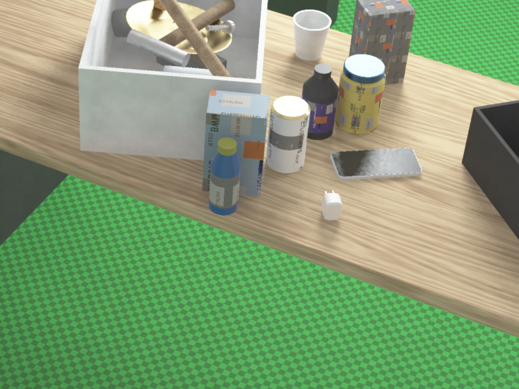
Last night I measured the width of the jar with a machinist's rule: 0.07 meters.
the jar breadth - 0.07 meters
